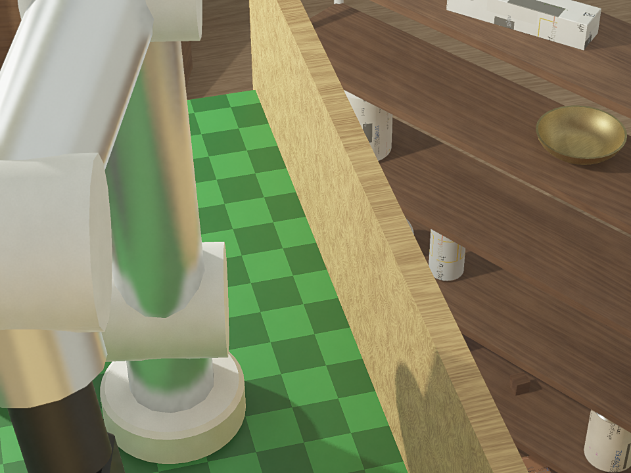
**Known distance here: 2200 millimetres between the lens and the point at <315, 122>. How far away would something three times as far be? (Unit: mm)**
6600 millimetres

